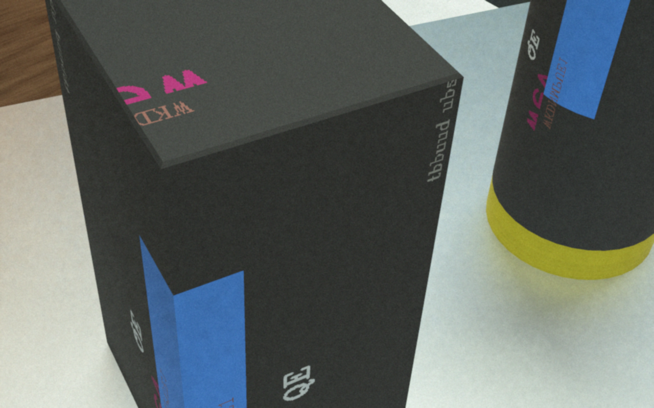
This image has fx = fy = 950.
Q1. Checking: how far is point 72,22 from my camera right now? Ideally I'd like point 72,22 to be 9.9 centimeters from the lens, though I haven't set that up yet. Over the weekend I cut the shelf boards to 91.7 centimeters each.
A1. ~20 centimeters

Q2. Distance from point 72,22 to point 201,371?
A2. ~8.1 centimeters

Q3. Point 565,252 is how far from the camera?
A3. ~32.7 centimeters

